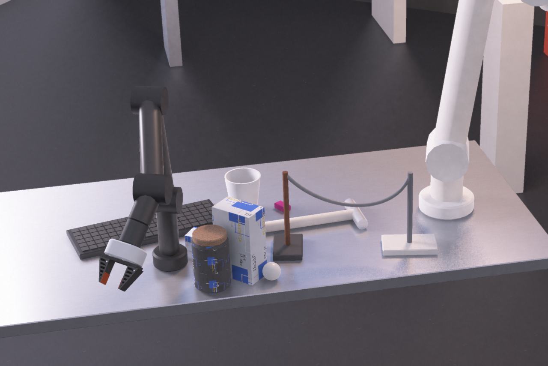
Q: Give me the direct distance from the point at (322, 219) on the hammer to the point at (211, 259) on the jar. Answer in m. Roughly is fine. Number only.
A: 0.4
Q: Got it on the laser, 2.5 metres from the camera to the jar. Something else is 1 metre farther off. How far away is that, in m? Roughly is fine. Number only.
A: 3.5
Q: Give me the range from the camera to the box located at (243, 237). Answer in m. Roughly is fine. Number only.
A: 2.5
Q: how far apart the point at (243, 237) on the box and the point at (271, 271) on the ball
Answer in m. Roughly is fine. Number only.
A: 0.1
